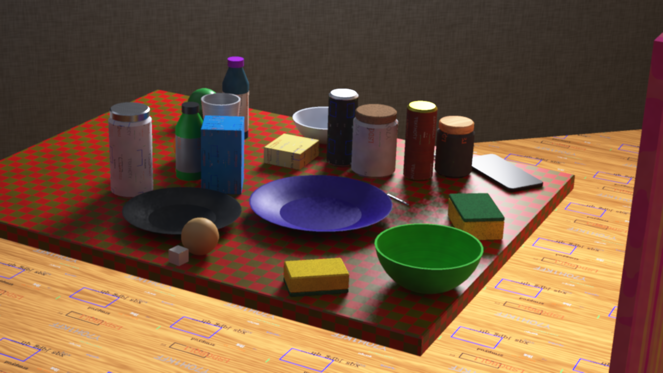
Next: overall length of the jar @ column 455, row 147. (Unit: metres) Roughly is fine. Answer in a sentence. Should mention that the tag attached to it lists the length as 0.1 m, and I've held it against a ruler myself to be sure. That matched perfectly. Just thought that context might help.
The span of the jar @ column 455, row 147 along its longest direction is 0.1 m.
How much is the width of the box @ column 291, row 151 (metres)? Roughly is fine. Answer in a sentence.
For the box @ column 291, row 151, the width is 0.1 m.
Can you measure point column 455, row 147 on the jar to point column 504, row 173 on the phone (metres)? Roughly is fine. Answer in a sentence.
Taking depth into account, point column 455, row 147 on the jar and point column 504, row 173 on the phone are 0.1 m apart.
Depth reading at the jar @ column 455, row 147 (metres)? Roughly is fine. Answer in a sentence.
The distance between the lens and the jar @ column 455, row 147 is 2 m.
